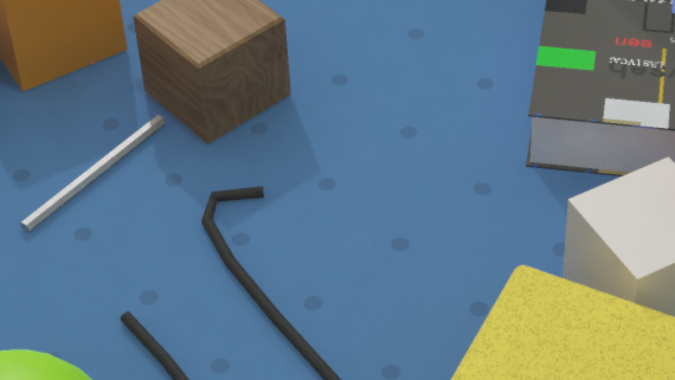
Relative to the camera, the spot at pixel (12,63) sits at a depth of 766 mm.
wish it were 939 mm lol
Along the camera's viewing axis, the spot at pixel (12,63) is 766 mm out.
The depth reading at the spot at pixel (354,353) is 663 mm.
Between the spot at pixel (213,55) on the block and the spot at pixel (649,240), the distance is 196 mm.
